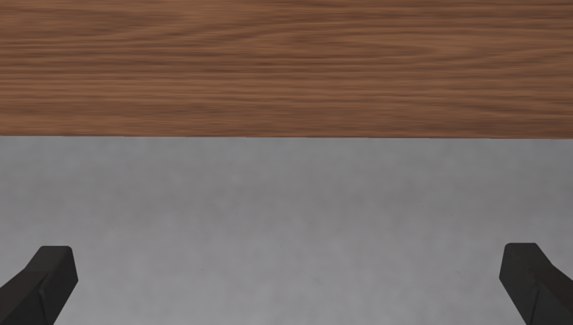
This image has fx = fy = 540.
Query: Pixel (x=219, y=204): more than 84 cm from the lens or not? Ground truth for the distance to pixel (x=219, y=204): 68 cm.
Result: no
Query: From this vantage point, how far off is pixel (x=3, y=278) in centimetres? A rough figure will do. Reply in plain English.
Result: That's 54 cm.
